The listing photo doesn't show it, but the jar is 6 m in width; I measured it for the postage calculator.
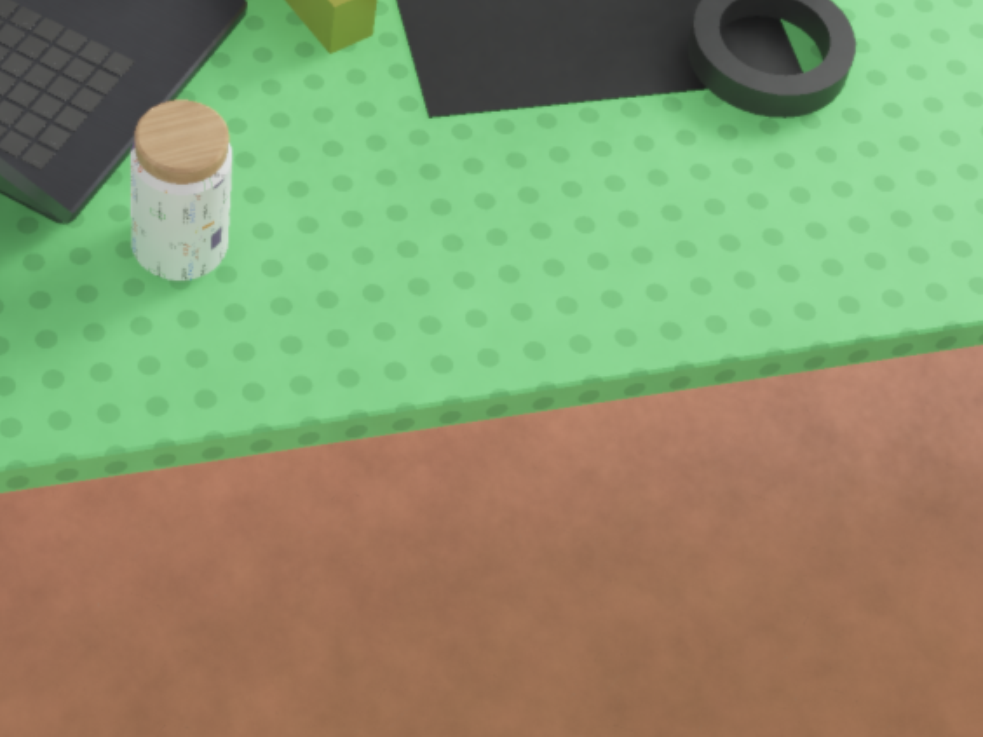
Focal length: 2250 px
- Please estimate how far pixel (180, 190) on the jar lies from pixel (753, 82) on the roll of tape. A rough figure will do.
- 42 centimetres
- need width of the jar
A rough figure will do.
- That 6 m doesn't fit this picture. I'd estimate 6 centimetres.
